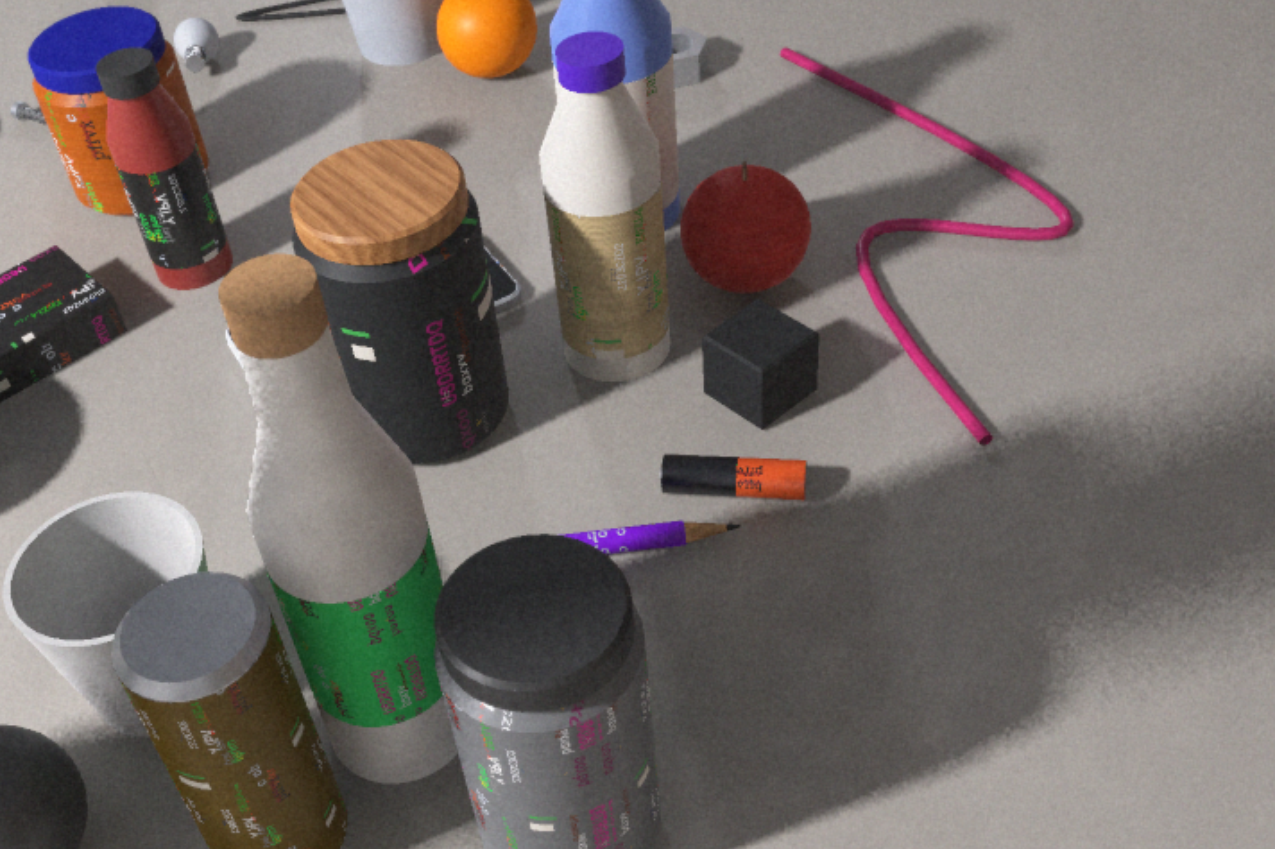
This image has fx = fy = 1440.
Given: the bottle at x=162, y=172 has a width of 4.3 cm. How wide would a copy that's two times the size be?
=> 8.6 cm
